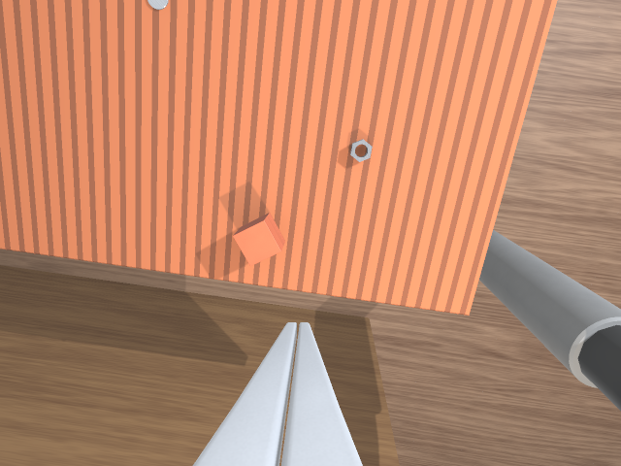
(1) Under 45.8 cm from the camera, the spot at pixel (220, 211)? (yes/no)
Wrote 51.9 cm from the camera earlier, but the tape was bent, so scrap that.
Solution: Yes.
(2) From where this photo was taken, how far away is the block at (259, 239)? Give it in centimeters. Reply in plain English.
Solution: The depth is 36.5 cm.
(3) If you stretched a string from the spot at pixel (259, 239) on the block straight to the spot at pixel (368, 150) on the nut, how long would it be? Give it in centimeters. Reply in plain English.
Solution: My estimate is 13.8 cm.
